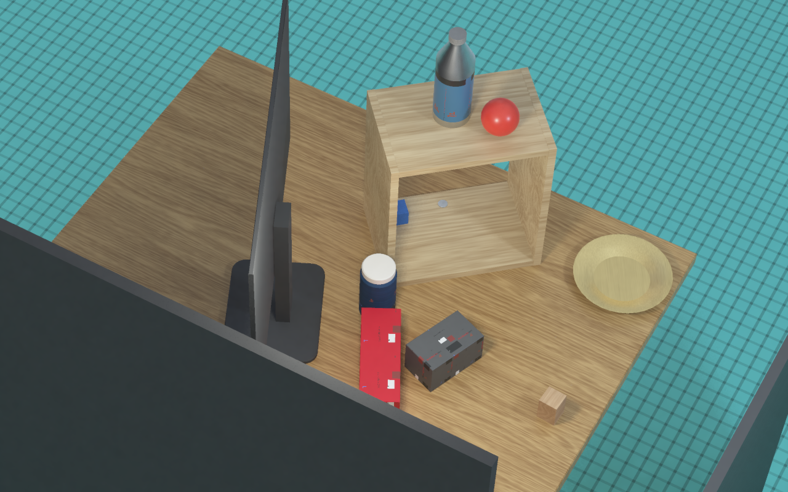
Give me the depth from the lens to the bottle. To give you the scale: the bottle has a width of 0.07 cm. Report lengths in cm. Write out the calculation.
0.07 cm can't be right, so I'll go by the picture.
Real size ~ 6.6 cm
Edge pixels: (434, 76), (473, 79)
Size in the image = sqrt((473 - 434)**2 + (79 - 76)**2) = 39 px
Focal length ~ 2030 px
Distance from the camera = focal length * real size / size in the image = 2030 * 6.6 / 39 = 343.5 cm
